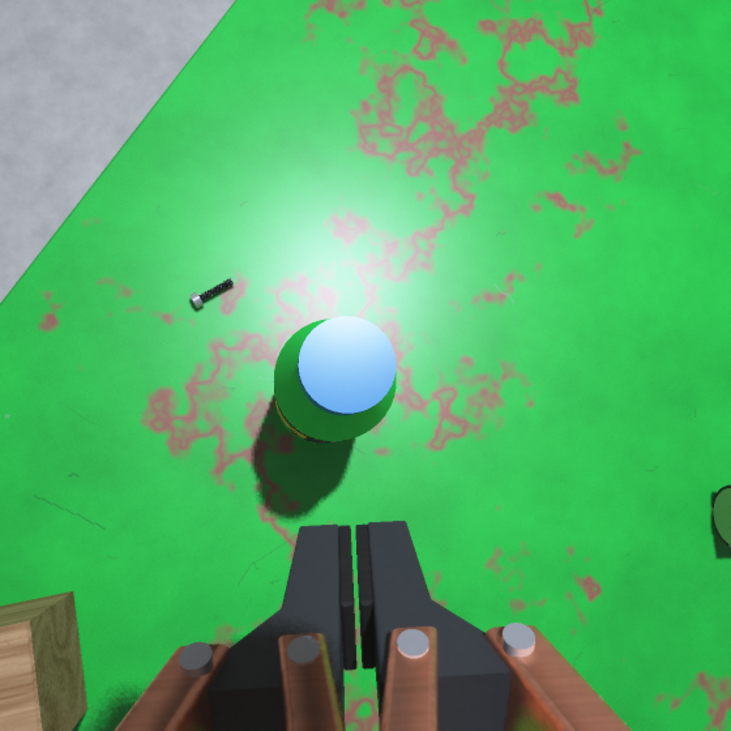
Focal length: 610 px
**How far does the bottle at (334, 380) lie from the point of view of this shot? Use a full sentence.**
The camera is separated from the bottle at (334, 380) by 18.5 centimetres.

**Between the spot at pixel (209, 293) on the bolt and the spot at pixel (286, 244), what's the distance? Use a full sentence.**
The vector from the spot at pixel (209, 293) on the bolt to the spot at pixel (286, 244) has a length of 4.8 centimetres.

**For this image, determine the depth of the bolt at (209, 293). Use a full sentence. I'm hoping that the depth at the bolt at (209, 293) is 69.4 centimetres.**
The depth at the bolt at (209, 293) is 30.7 centimetres.

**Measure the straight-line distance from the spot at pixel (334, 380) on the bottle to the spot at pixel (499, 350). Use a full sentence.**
Measured in 3D, the distance from the spot at pixel (334, 380) on the bottle to the spot at pixel (499, 350) is 16.7 centimetres.

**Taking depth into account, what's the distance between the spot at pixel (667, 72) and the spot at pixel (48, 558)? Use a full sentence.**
The vector from the spot at pixel (667, 72) to the spot at pixel (48, 558) has a length of 43.3 centimetres.

